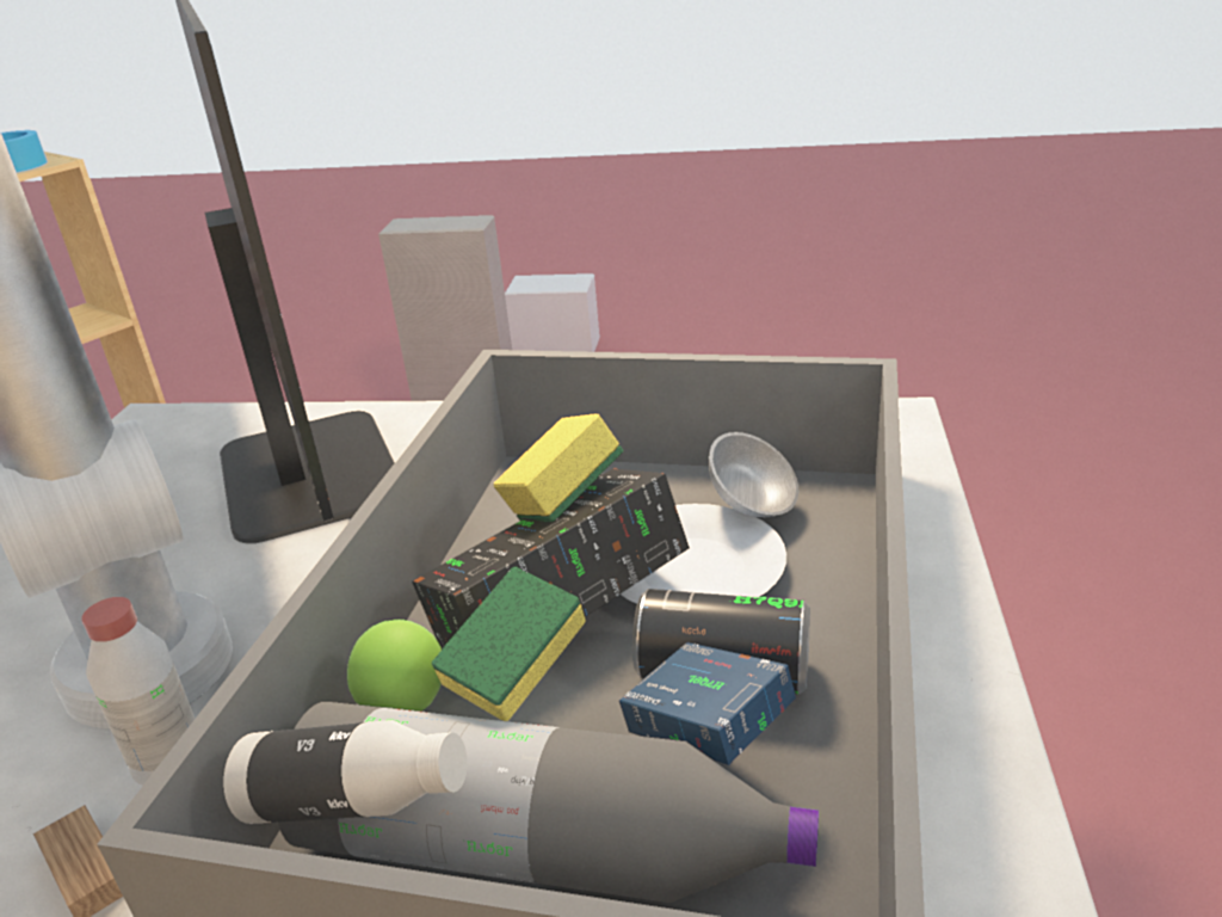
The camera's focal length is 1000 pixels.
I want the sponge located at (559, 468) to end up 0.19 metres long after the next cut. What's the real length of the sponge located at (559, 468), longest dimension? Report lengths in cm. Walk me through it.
Distance ≈ 78.8 cm
Edge pixels: (513, 511), (605, 425)
Size in the image = √((605 - 513)² + (511 - 425)²) = 126 px
Physical size = distance × size in the image / focal length = 78.8 × 126 / 1000 = 9.9 cm
